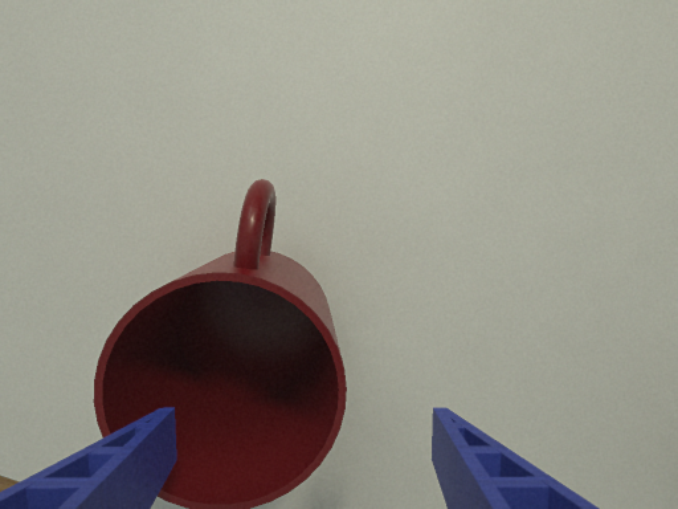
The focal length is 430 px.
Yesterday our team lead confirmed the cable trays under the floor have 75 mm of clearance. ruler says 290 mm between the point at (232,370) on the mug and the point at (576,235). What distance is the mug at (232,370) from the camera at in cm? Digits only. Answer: 32.4
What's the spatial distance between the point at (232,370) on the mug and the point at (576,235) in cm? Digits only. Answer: 29
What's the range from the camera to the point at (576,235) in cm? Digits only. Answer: 34.1
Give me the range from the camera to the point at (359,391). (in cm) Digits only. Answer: 33.9
